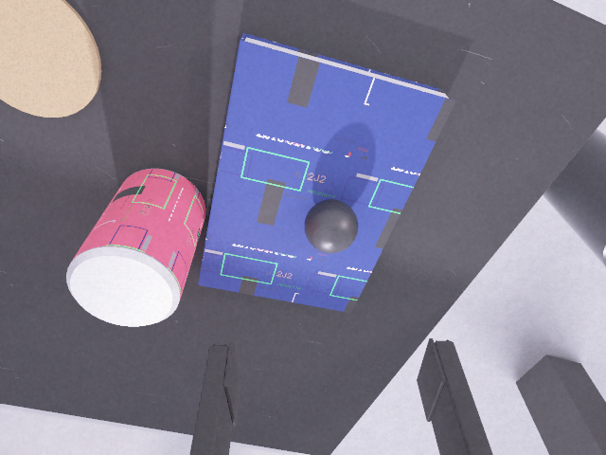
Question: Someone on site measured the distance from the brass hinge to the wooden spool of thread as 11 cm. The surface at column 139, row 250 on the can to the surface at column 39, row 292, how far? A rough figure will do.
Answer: 24 cm

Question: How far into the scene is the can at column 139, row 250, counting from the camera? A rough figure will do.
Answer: 27 cm

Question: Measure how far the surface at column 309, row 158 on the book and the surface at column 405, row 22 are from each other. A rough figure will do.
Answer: 11 cm

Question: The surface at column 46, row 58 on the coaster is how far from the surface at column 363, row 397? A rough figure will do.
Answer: 50 cm

